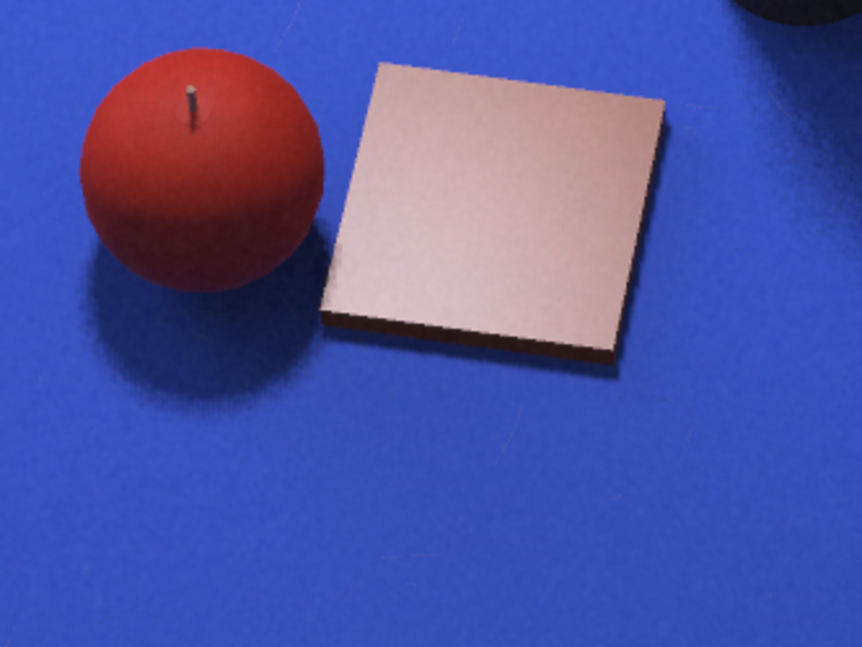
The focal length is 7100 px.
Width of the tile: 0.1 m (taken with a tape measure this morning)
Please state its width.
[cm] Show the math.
Physical size ≈ 10.0 cm (as stated)
So the width is 10.0 cm.
